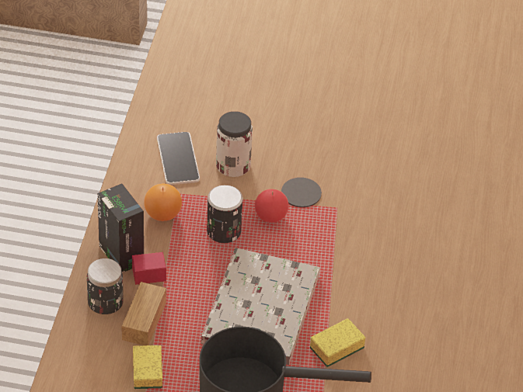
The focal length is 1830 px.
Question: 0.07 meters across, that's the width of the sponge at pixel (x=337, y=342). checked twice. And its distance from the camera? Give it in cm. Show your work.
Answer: Real size ≈ 7.0 cm (as stated)
Endpoints: (330, 328), (345, 357)
Size in pixels = sqrt((345 - 330)^2 + (357 - 328)^2) = 33 px
Distance = focal length * real size / size in pixels = 1830 * 7.0 / 33 = 388.2 cm
